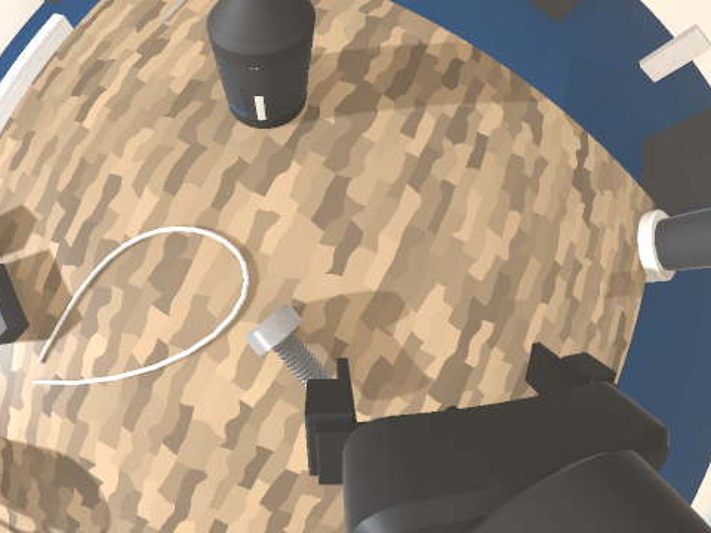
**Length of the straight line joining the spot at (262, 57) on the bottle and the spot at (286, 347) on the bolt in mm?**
178

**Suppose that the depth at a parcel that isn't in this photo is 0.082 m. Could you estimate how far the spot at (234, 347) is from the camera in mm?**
235

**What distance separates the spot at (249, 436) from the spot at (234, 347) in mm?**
71

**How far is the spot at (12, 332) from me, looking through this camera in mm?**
180

